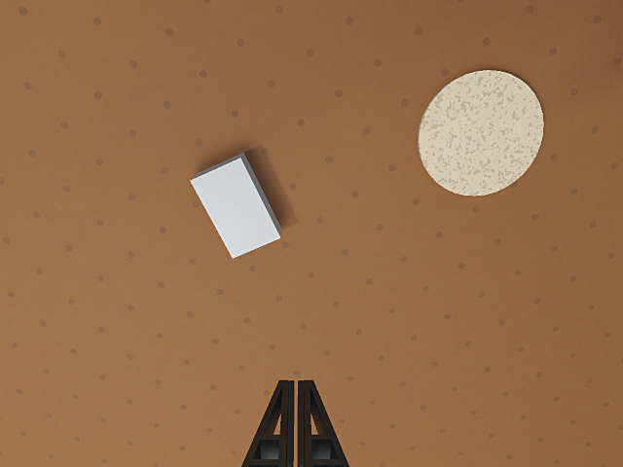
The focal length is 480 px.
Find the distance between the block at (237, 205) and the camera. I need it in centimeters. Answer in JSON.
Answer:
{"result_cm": 35.1}
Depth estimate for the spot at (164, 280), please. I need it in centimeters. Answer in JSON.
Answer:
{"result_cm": 39.3}
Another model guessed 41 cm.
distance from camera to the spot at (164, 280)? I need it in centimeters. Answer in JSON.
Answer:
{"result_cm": 39.3}
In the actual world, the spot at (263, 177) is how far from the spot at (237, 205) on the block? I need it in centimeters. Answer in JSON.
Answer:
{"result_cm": 3.2}
